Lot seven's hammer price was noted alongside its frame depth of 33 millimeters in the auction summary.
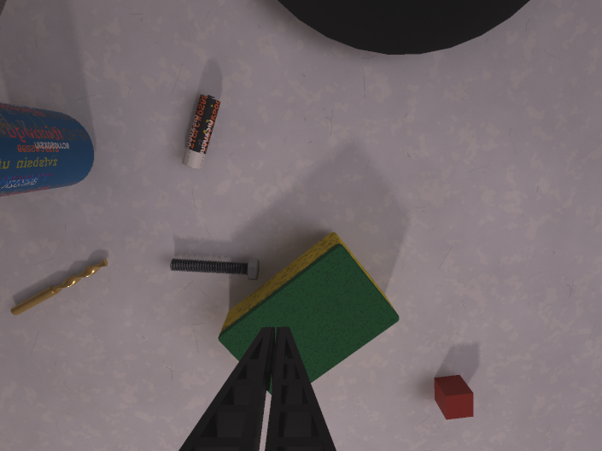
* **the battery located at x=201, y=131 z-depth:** 232 millimeters
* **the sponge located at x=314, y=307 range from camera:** 234 millimeters
